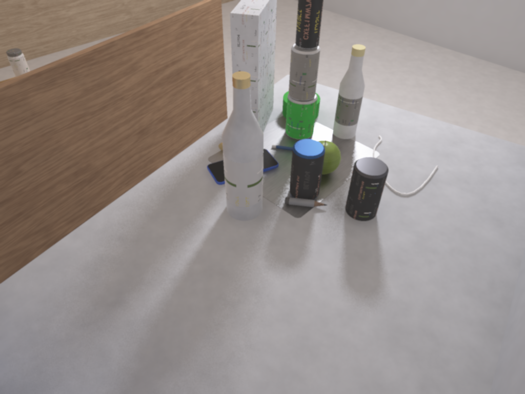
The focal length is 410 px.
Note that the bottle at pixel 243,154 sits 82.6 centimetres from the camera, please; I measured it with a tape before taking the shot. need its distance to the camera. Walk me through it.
Depth ≈ 82.6 cm (as stated)
There's nothing to calculate: the depth is 82.6 cm.
